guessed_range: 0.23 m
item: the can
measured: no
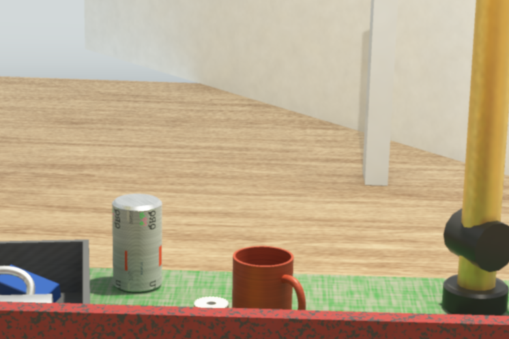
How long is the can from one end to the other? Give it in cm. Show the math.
Distance ≈ 171.1 cm
Edge pixels: (137, 194), (137, 292)
Apparent size = 292 - 194 = 98 px
Focal length ≈ 1280 px
Actual size = distance * apparent size / focal length = 171.1 * 98 / 1280 = 13.1 cm
